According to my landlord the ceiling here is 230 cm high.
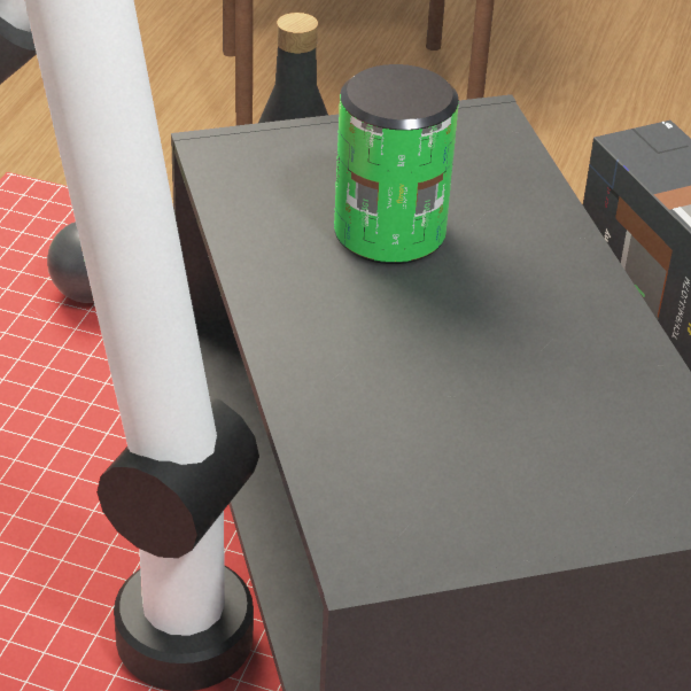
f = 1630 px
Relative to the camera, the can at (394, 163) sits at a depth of 100 cm.
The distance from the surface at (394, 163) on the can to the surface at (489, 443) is 19 cm.
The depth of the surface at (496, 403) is 96 cm.
